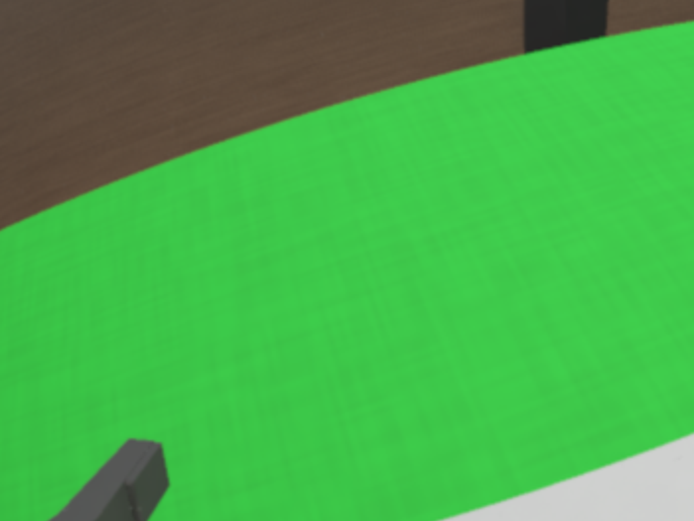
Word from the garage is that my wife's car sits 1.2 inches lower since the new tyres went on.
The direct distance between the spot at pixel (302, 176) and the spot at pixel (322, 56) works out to 67 inches.
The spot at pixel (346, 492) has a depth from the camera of 8.5 inches.
